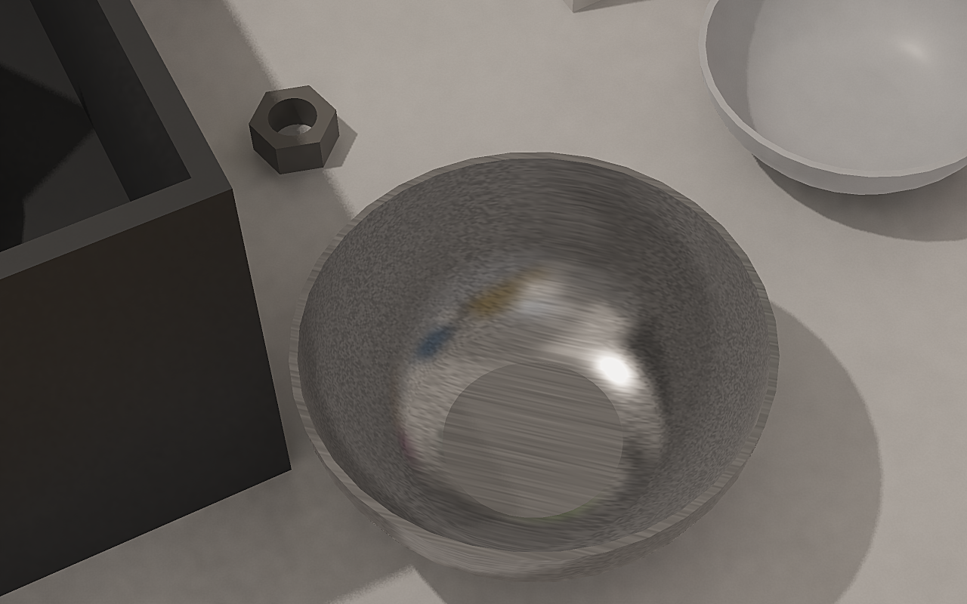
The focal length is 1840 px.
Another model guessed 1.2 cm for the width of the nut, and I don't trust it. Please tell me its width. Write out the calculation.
Distance ≈ 76.9 cm
Edges: (250, 136), (337, 122)
Size in pixels = √((337 − 250)² + (136 − 122)²) = 88 px
True size = distance × size in pixels ÷ focal length = 76.9 × 88 ÷ 1840 = 3.7 cm
